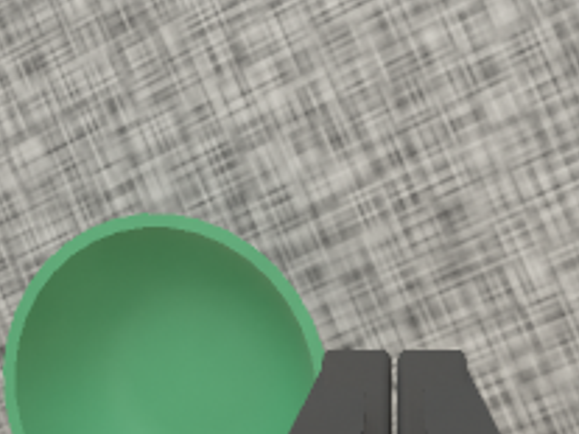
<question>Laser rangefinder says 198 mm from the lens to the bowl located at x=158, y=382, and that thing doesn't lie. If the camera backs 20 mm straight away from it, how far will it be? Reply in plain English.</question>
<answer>It works out to 218 mm.</answer>
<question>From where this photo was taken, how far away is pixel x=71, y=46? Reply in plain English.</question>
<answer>203 mm.</answer>
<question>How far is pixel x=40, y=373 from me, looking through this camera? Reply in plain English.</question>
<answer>That's 195 mm.</answer>
